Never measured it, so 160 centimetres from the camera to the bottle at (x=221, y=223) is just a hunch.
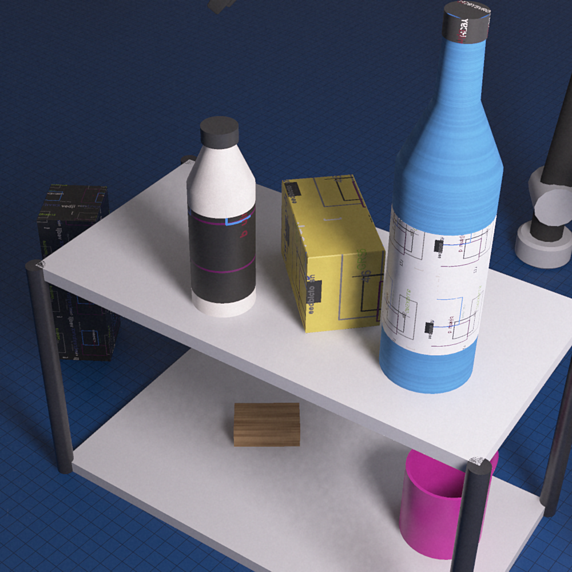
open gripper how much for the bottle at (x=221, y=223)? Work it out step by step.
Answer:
Distance from the camera ≈ 89.2 cm
Endpoints: (188, 217), (255, 215)
Apparent size = √((255 − 188)² + (217 − 215)²) = 67 px
Focal length ≈ 1100 px
Actual size = distance from the camera × apparent size / focal length = 89.2 × 67 / 1100 = 5.4 cm
